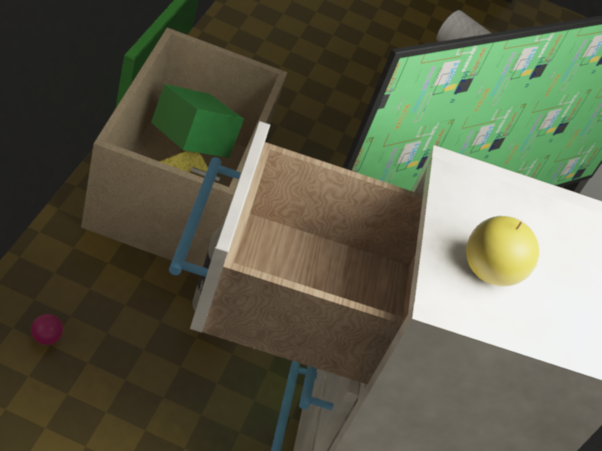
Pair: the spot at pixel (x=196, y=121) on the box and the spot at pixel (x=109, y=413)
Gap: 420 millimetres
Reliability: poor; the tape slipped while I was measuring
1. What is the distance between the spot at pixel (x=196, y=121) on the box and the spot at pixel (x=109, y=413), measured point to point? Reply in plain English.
Around 430 millimetres, point to point.
